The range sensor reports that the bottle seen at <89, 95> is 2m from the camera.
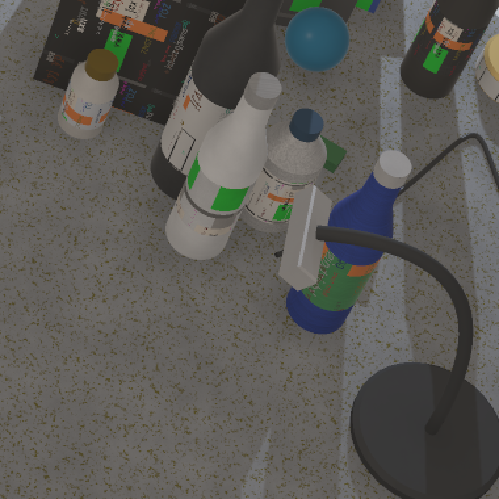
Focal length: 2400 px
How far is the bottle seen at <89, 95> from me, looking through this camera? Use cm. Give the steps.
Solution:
Distance ~ 200.0 cm, as given
So the depth is 200.0 cm.
